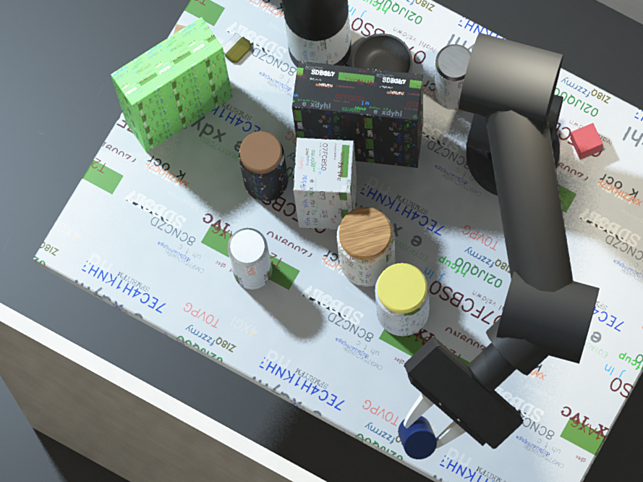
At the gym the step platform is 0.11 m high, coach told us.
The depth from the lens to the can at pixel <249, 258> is 4.09 m.
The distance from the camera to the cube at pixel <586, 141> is 4.24 m.
